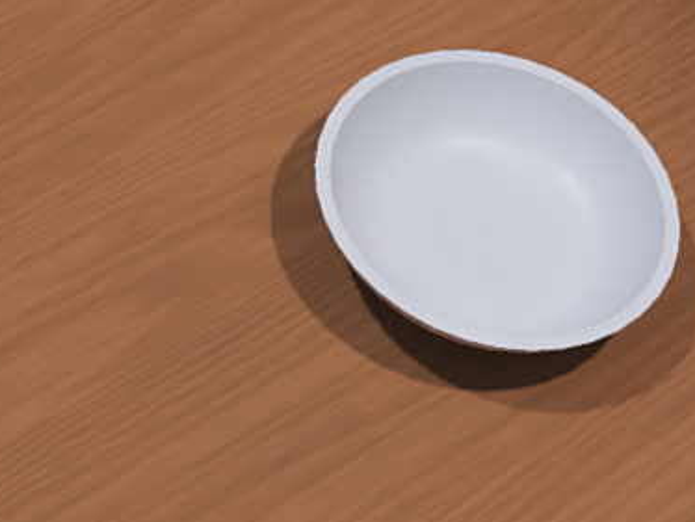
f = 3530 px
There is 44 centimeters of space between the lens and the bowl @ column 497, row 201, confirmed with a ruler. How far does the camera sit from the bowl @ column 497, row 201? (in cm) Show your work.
Distance from the camera ≈ 44.0 cm (your figure)
Answer: 44.0 cm
